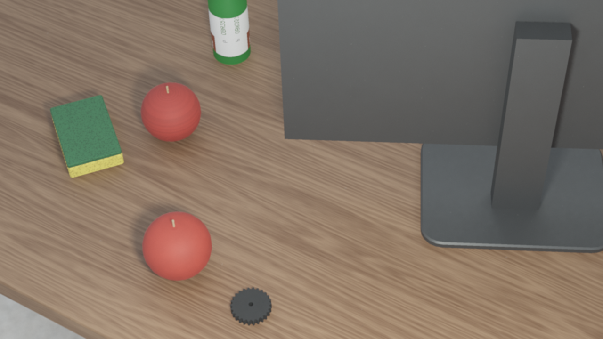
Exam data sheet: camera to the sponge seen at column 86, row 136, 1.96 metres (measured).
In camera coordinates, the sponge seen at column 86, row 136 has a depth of 1.96 metres.
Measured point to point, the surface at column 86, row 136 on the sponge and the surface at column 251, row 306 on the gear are 0.42 metres apart.
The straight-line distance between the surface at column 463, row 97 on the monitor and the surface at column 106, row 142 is 0.59 metres.
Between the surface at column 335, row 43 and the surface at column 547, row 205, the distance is 0.45 metres.
